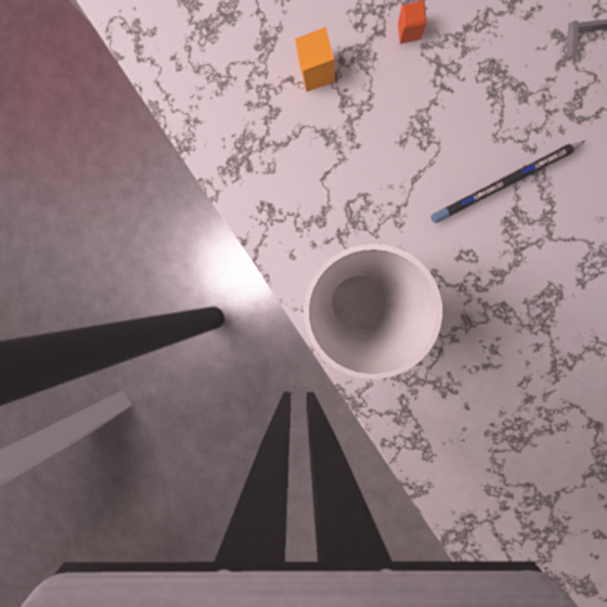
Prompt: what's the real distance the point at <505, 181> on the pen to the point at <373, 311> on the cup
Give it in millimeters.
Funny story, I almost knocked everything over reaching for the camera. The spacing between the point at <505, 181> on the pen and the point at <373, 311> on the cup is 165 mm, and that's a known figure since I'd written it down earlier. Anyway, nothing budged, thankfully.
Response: 165 mm

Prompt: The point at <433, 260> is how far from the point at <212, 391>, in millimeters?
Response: approximately 1160 mm

